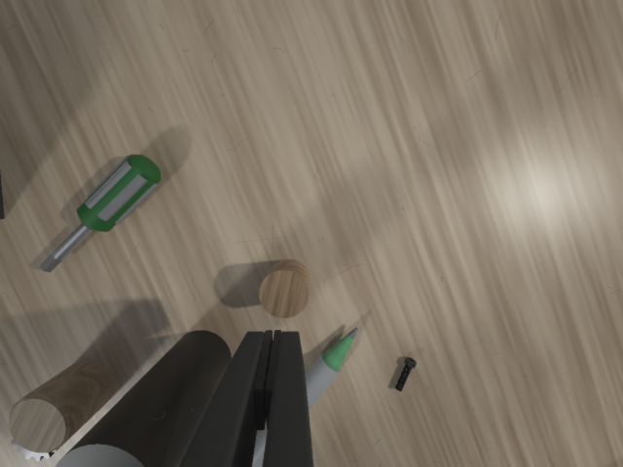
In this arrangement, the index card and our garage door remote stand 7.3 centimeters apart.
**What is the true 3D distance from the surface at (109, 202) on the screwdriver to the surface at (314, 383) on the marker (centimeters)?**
approx. 13.7 centimeters

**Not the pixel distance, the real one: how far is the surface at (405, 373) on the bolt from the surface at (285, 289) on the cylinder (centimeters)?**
approx. 8.5 centimeters

